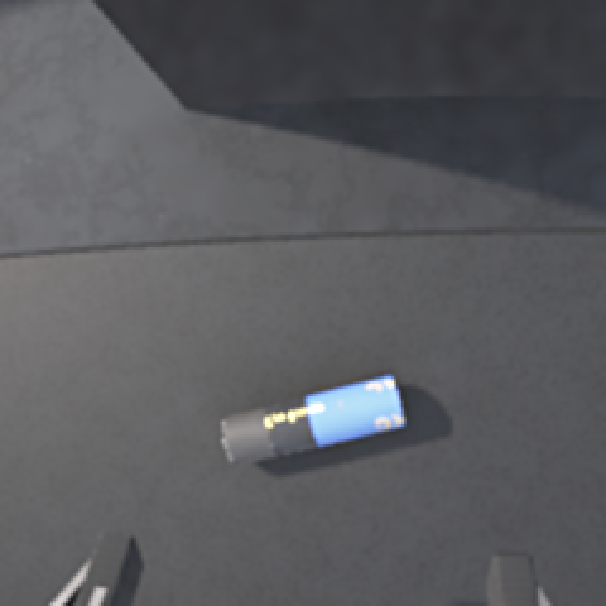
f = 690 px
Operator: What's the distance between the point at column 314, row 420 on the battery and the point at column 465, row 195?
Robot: 0.87 m
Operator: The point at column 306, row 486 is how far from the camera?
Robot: 0.2 m
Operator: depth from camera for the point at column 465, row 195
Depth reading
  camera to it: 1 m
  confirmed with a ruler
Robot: 1 m
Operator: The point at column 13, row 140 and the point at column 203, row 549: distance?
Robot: 1.07 m
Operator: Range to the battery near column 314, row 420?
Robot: 0.18 m
